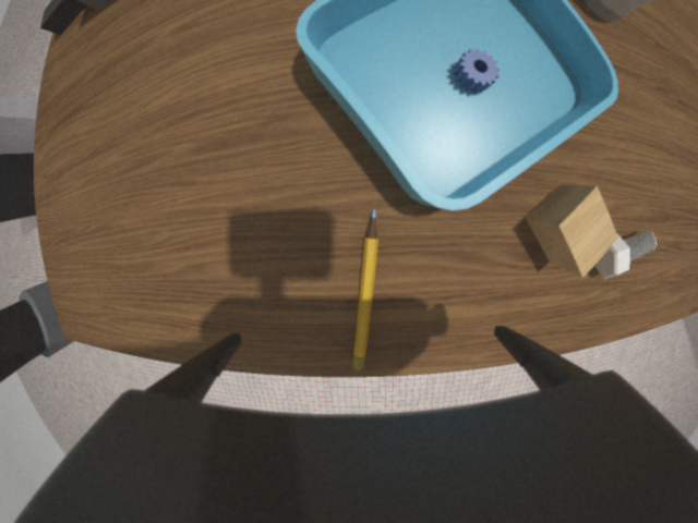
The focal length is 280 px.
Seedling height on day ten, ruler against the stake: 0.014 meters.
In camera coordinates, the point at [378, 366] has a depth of 0.171 meters.
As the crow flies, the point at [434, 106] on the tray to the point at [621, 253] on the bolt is 0.144 meters.
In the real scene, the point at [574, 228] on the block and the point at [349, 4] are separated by 0.158 meters, point to point.
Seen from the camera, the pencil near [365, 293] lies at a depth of 0.153 meters.
